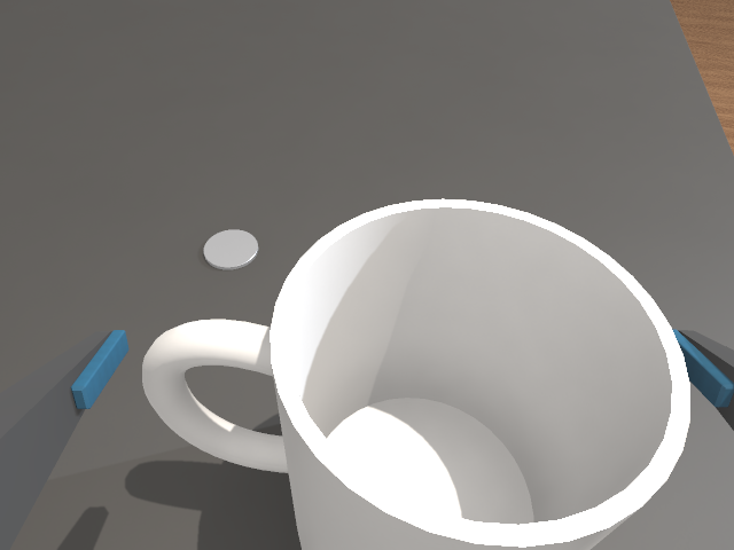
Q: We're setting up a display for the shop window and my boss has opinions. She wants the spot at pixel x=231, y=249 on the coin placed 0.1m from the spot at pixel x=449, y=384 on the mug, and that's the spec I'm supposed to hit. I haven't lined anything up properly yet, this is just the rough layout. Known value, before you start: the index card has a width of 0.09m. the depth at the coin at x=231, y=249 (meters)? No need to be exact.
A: 0.24m
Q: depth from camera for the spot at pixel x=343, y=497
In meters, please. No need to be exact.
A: 0.08m
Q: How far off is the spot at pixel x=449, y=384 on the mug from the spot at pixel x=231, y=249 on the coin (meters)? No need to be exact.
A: 0.12m
